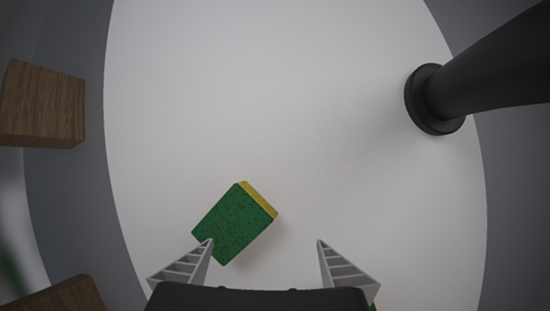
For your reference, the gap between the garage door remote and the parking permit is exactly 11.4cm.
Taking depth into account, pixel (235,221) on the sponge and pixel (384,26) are 30.8cm apart.
